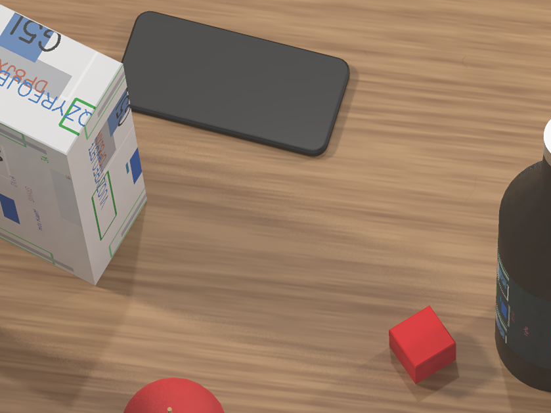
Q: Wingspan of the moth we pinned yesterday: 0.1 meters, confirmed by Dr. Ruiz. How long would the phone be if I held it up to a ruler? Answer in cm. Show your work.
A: Depth ≈ 246.9 cm
Edge pixels: (123, 56), (338, 110)
Apparent size = √((338 - 123)² + (110 - 56)²) = 222 px
Focal length ≈ 3920 px
True size = depth × apparent size / focal length = 246.9 × 222 / 3920 = 14.0 cm
